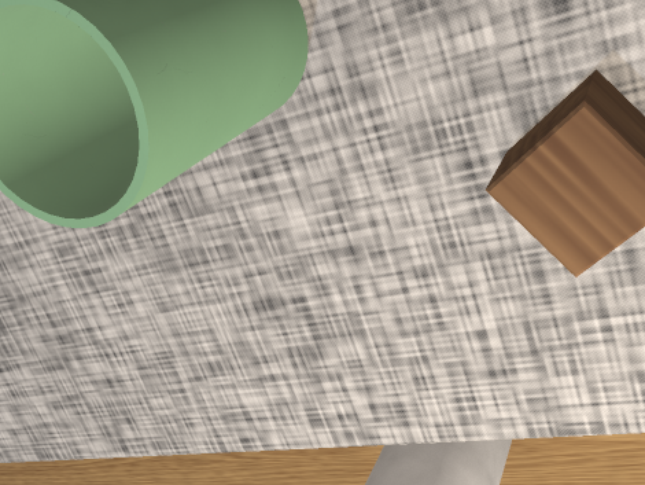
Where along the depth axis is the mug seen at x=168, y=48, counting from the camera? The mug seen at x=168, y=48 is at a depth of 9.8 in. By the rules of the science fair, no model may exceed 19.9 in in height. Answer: 9.8 in
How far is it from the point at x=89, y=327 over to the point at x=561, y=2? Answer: 12.2 in
